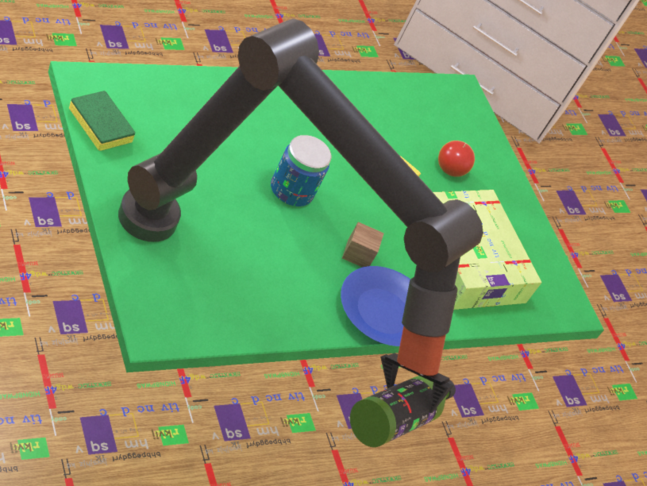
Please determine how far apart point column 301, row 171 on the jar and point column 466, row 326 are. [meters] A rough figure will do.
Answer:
0.4 metres.
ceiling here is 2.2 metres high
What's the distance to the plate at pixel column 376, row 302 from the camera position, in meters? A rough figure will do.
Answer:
2.1 metres.
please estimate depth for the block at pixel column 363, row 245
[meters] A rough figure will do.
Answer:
2.2 metres.
